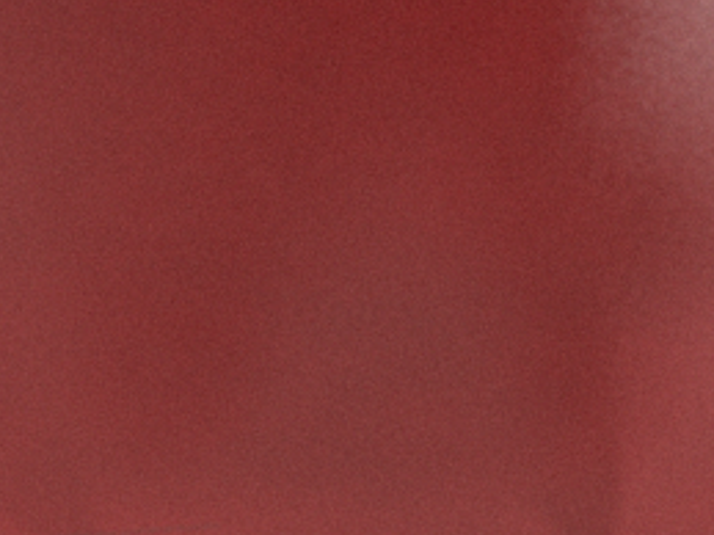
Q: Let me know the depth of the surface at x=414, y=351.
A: Roughly 11 centimeters.
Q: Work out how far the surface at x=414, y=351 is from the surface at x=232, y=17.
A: Roughly 3.1 centimeters.
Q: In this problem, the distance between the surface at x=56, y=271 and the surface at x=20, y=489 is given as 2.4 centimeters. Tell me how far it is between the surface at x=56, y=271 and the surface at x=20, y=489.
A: 2.4 centimeters.
